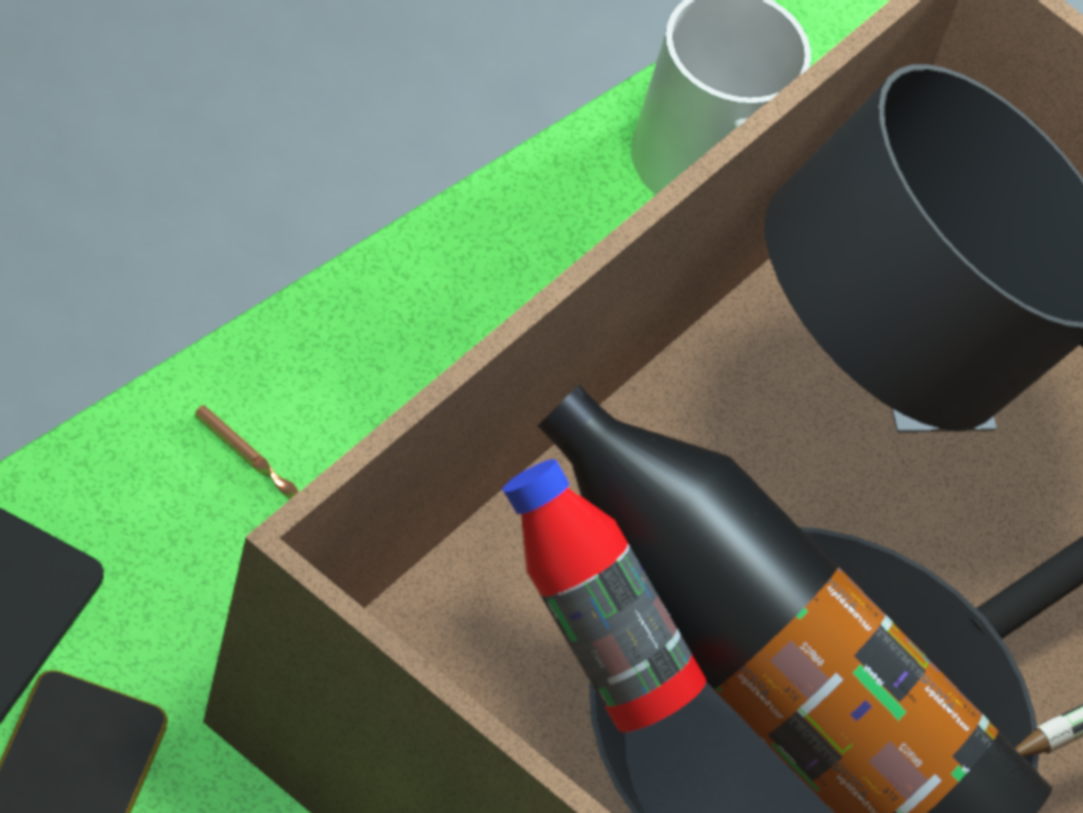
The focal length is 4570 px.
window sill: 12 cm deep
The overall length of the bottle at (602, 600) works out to 14 cm.
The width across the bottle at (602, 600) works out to 5 cm.
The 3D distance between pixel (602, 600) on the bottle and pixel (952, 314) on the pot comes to 24 cm.
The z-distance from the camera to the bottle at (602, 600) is 222 cm.
